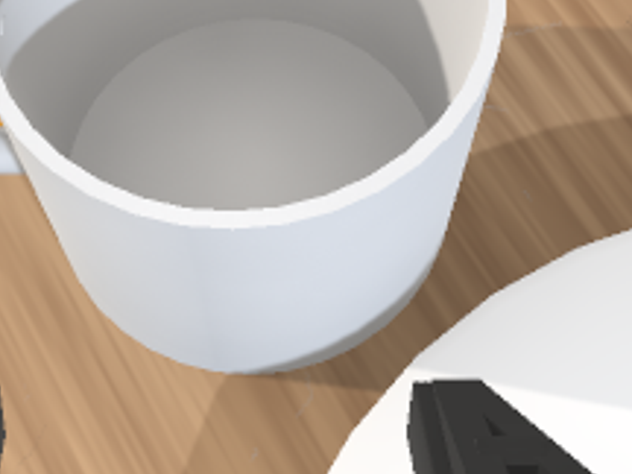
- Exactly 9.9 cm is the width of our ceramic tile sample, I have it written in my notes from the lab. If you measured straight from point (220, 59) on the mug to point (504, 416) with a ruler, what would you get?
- approx 19.3 cm
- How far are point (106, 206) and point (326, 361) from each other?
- Estimated: 8.7 cm.
